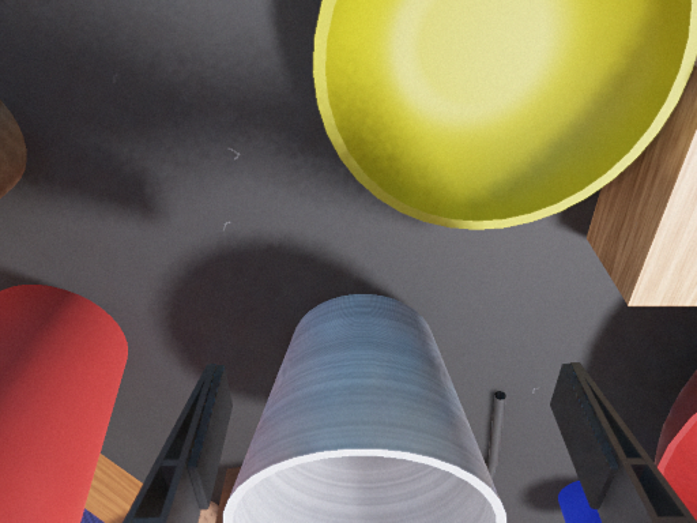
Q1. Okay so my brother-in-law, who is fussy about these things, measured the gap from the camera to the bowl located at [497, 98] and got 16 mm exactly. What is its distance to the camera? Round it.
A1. About 16 cm, going by the photo. Is 16 mm a typo?

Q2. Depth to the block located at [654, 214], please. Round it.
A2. 15 cm

